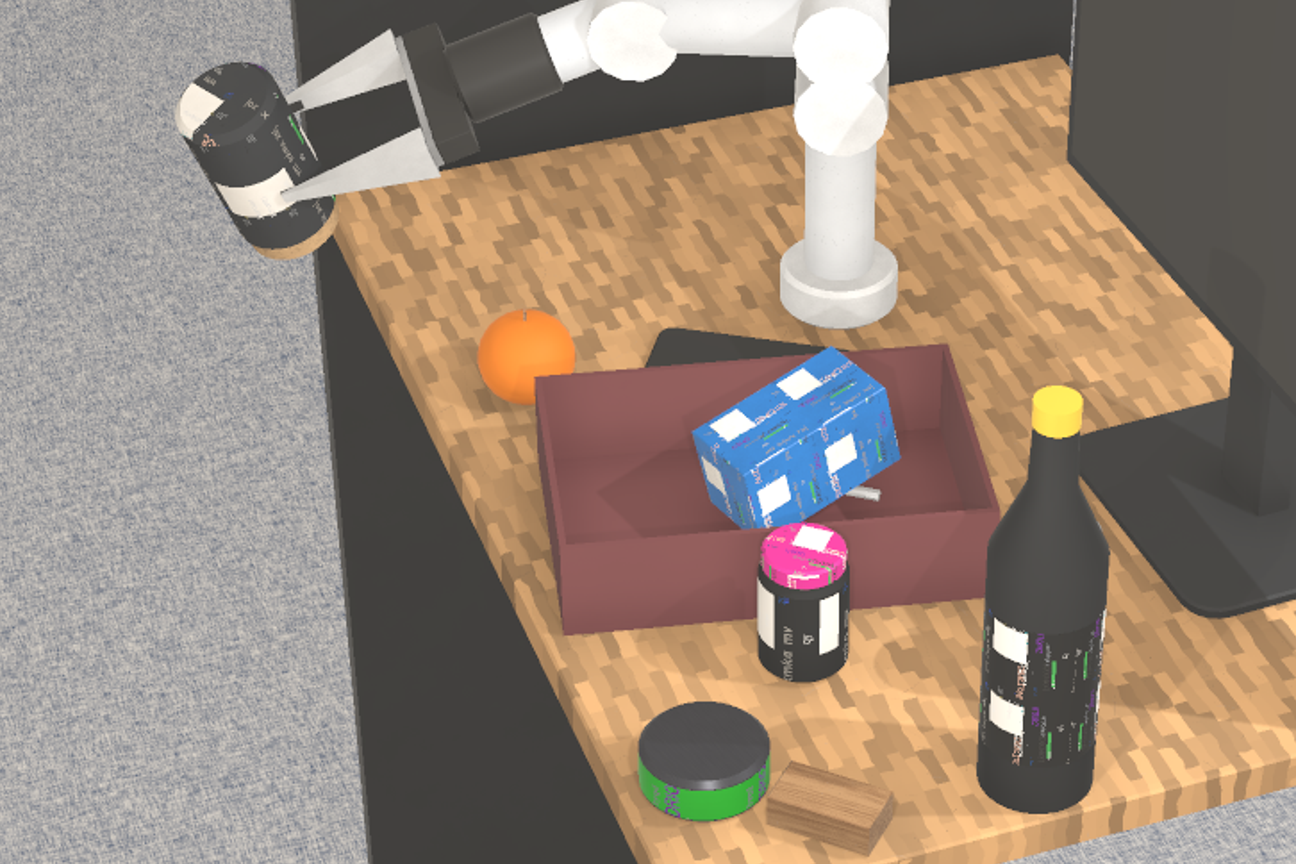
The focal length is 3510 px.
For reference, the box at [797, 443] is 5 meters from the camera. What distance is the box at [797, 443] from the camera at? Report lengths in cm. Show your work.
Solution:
Distance from the camera = 500.0 cm (as stated)
So the depth is 500.0 cm.
